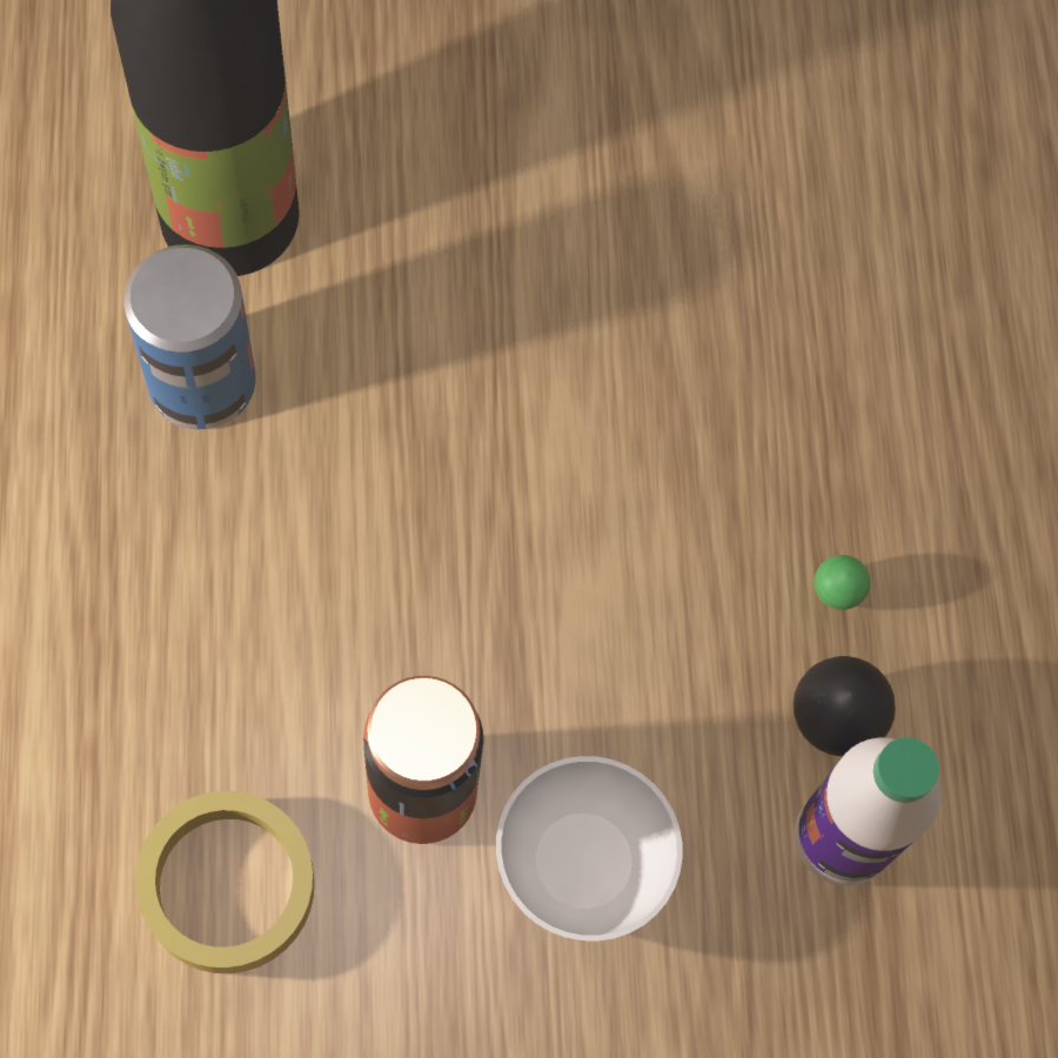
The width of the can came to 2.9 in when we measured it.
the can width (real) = 2.9 in
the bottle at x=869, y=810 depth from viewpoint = 49.4 in
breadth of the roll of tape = 4.5 in
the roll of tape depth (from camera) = 54.6 in
